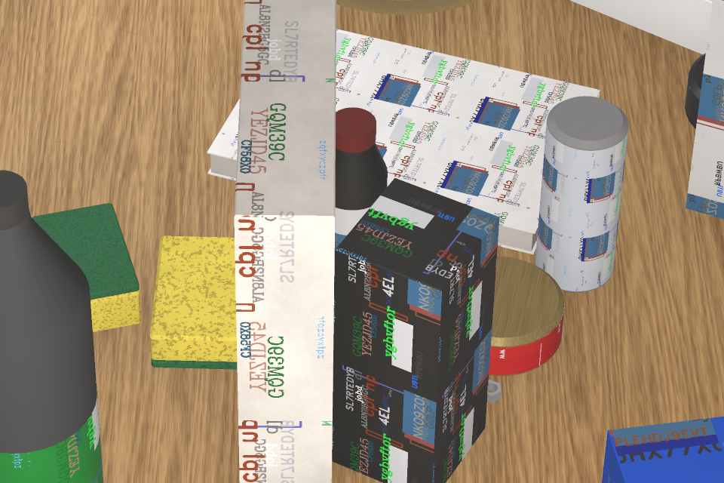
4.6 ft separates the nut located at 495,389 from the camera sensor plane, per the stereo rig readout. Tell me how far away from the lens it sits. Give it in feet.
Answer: It's 4.6 ft.
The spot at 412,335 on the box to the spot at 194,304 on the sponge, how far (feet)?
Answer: It comes to 0.6 ft.
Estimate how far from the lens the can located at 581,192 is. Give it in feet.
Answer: It's 4.6 ft away.
